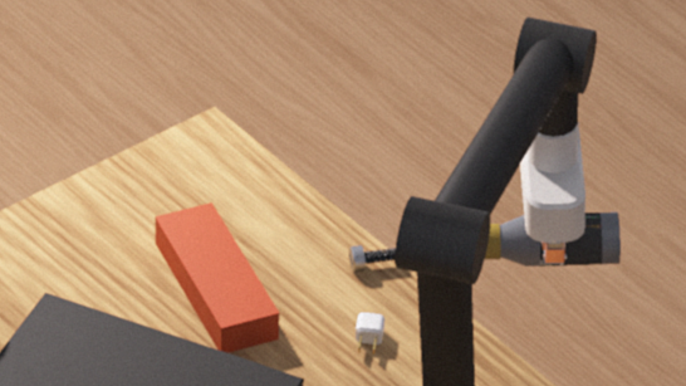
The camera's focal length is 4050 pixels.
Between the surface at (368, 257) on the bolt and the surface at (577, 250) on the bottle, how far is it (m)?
0.23

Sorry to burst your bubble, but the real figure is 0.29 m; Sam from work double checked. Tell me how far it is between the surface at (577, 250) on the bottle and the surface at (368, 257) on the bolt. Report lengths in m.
0.29

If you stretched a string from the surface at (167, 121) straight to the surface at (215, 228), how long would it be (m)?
1.58

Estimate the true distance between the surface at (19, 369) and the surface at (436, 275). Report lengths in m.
0.77

